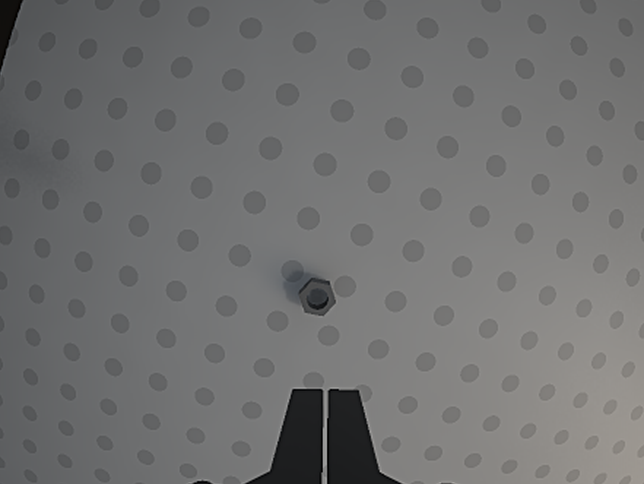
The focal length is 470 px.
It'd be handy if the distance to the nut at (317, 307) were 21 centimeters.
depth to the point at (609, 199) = 23.1 centimeters
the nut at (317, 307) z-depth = 23.2 centimeters
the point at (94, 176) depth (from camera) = 22.4 centimeters
